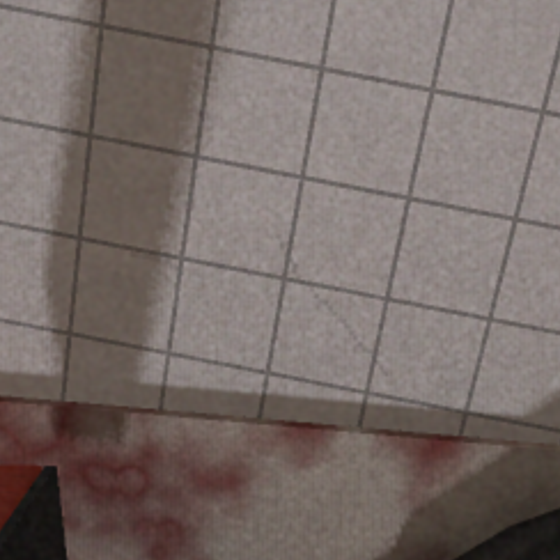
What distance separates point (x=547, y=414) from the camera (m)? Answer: Along the camera's viewing axis, point (x=547, y=414) is 0.103 meters out.
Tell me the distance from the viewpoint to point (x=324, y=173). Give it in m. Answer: In camera coordinates, point (x=324, y=173) has a depth of 0.097 meters.
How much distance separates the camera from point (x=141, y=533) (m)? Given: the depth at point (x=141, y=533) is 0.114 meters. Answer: Seen from the camera, point (x=141, y=533) lies at a depth of 0.114 meters.
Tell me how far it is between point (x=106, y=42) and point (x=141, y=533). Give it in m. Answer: The vector from point (x=106, y=42) to point (x=141, y=533) has a length of 0.063 meters.
